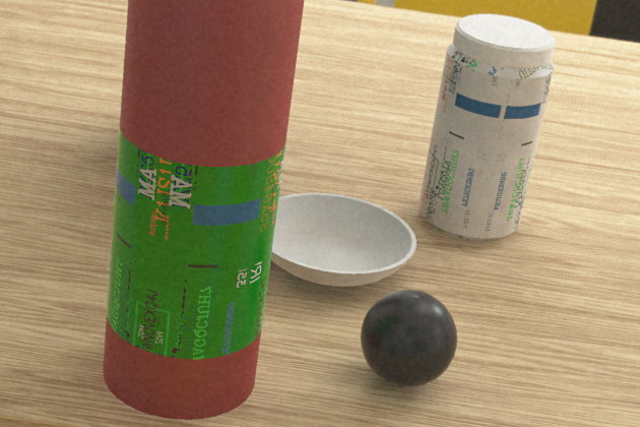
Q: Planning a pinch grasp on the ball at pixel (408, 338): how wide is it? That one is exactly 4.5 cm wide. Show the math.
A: Actual size = 4.5 cm (from the question)
Answer: 4.5 cm
